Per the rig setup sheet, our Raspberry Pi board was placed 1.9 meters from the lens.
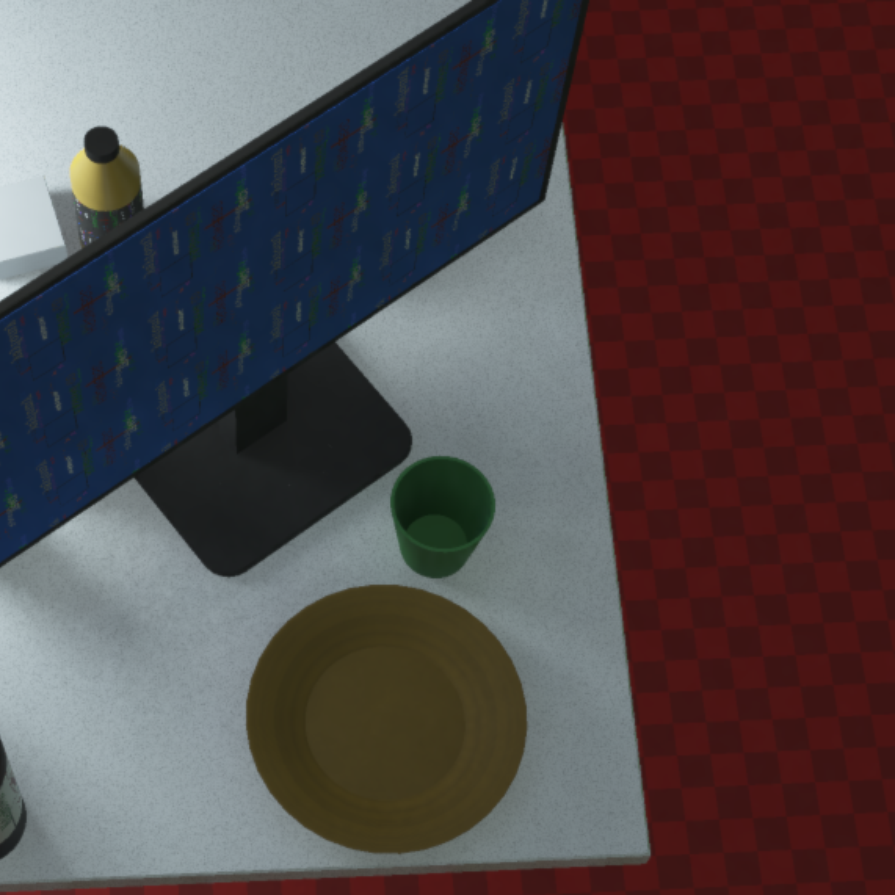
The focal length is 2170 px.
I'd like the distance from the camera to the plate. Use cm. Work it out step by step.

Real size ≈ 22.9 cm
Endpoints: (246, 719), (525, 719)
Size in the image = 525 - 246 = 279 px
Distance from the camera = focal length × real size / size in the image = 2170 × 22.9 / 279 = 178.1 cm
